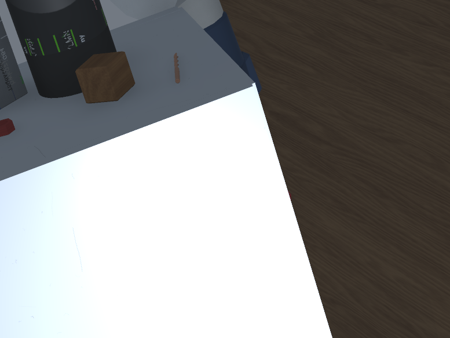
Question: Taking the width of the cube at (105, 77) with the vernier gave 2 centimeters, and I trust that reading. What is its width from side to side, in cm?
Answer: 2 centimeters

